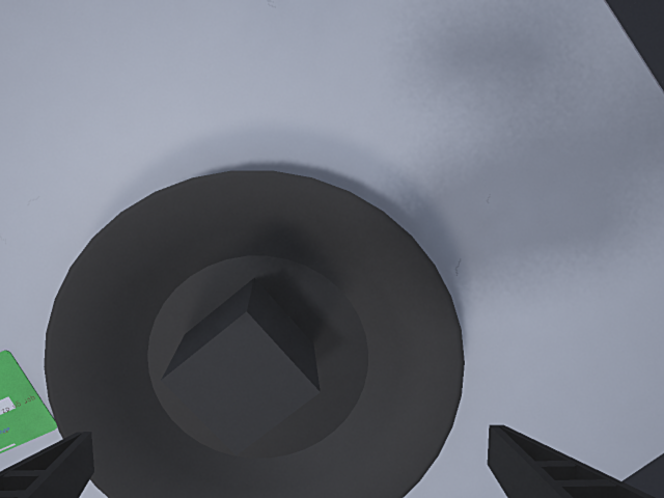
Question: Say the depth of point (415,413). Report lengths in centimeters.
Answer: Approximately 25.7 centimetres.

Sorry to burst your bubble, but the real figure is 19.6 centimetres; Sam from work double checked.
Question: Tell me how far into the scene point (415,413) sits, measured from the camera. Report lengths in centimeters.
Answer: 19.6 centimetres.

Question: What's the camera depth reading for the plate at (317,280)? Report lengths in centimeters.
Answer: Approximately 18.9 centimetres.

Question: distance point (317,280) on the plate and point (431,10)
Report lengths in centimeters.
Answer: Approximately 10.8 centimetres.

